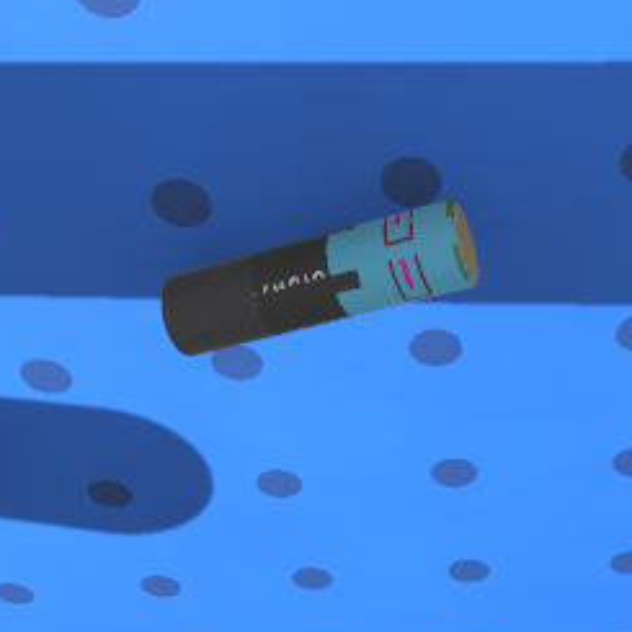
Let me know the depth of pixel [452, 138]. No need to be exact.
Looks like 0.16 m.
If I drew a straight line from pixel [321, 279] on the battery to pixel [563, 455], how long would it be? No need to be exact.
That's roughly 0.1 m.
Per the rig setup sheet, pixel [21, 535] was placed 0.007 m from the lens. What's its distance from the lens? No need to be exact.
I think there's been a mix-up: it looks like 0.28 m, not 0.007 m.
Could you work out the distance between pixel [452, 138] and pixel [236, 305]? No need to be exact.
Close to 0.06 m.
